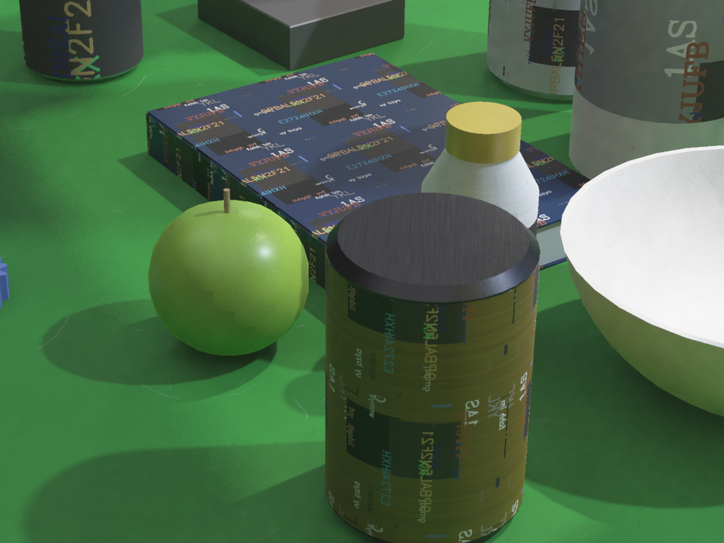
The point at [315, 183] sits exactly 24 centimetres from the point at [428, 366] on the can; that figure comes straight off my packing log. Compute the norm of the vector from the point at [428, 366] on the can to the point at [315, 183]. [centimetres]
24 cm.
